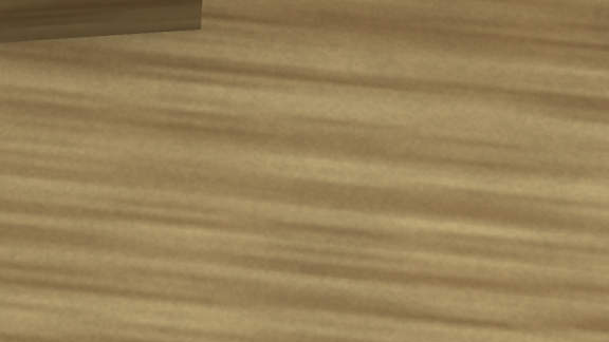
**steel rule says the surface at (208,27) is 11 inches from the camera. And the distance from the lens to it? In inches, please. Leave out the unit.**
11

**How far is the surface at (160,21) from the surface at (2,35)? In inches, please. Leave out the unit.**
0.9

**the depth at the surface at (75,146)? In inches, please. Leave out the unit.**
10.4

